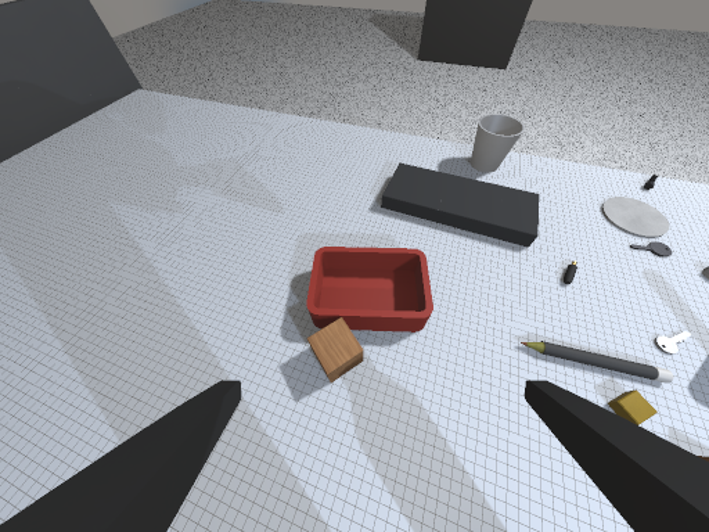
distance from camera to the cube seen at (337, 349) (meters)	0.265
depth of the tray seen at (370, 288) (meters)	0.35
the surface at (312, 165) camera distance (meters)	0.515
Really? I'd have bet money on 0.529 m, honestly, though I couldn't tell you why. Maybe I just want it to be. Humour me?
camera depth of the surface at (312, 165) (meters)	0.515
